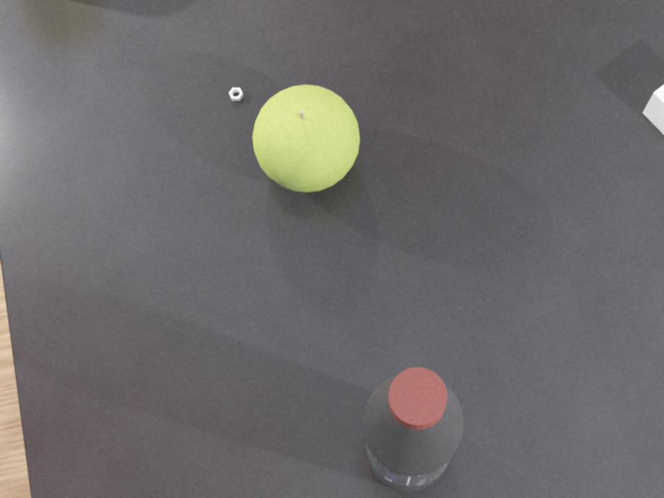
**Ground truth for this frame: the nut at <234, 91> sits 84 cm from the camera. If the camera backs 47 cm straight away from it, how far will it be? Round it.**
131 cm.

